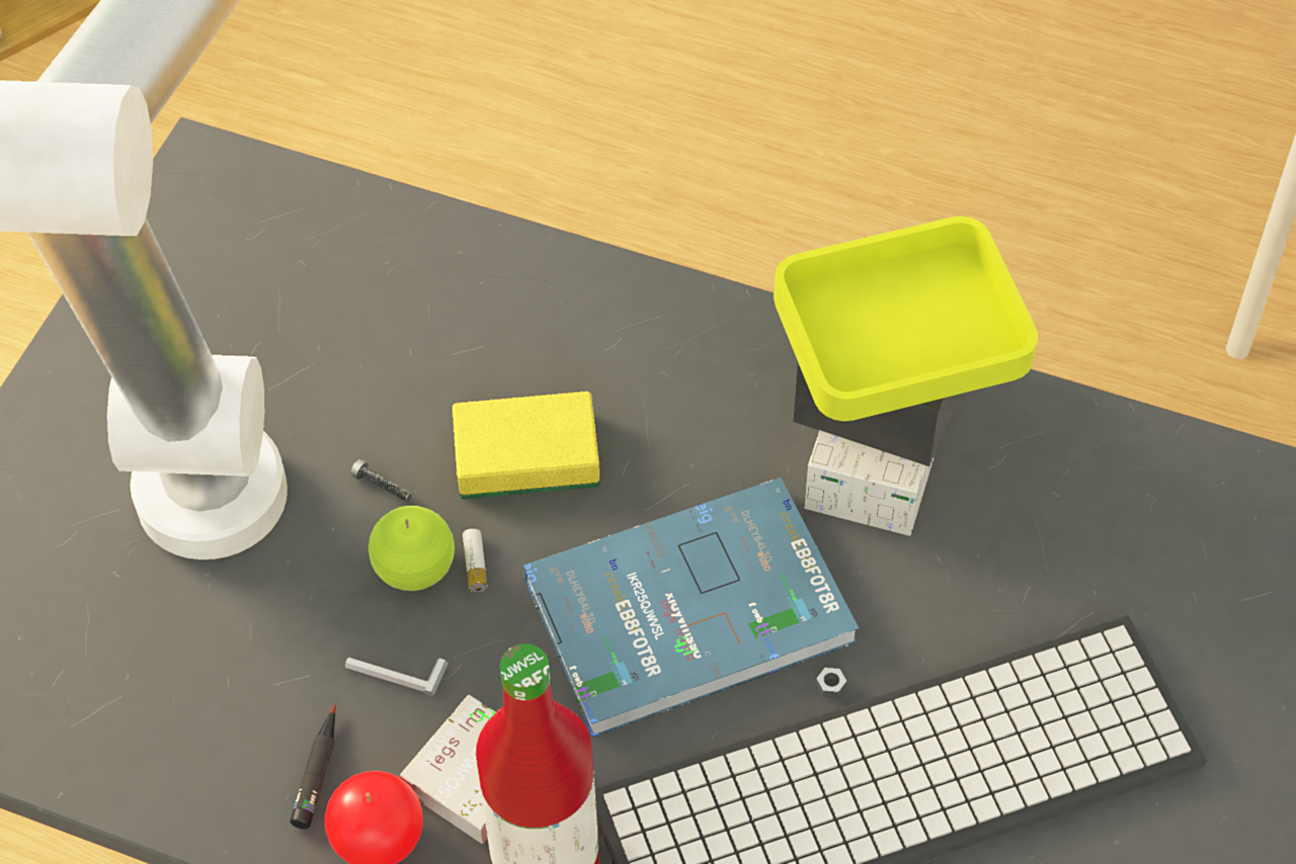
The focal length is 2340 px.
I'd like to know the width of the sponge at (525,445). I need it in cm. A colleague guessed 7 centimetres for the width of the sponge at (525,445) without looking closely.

8

